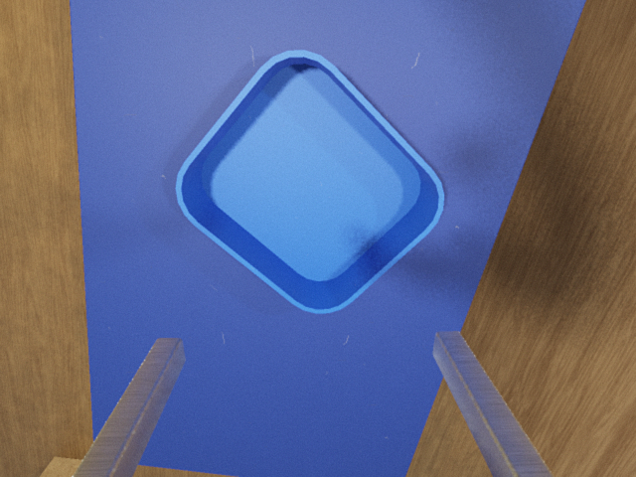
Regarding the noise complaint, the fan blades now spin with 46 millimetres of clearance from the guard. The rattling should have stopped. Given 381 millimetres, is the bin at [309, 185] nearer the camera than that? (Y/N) N
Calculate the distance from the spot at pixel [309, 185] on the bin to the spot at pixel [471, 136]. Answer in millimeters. Roughly 208 millimetres.
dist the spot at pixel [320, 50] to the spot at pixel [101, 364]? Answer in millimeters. Roughly 552 millimetres.
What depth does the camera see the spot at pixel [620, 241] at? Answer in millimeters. The depth is 590 millimetres.
